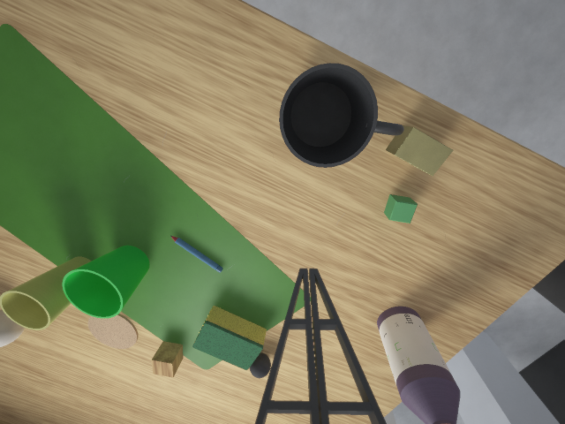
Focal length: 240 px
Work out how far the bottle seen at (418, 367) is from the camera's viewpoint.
The depth of the bottle seen at (418, 367) is 300 millimeters.
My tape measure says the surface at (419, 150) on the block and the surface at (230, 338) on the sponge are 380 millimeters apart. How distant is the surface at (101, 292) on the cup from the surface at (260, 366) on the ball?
A straight line from the surface at (260, 366) on the ball to the surface at (101, 292) on the cup would be 284 millimeters long.
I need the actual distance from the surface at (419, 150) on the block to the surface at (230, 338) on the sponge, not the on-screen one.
The Euclidean distance from the surface at (419, 150) on the block to the surface at (230, 338) on the sponge measures 380 millimeters.
